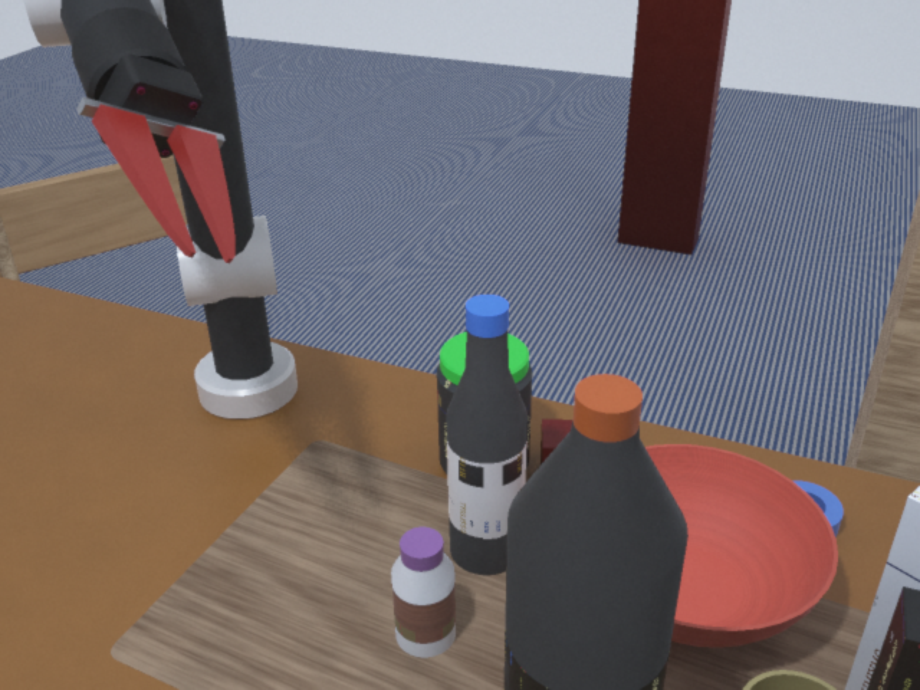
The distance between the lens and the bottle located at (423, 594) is 64cm.
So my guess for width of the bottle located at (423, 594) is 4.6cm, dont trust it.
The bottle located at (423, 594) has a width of 4.3cm.
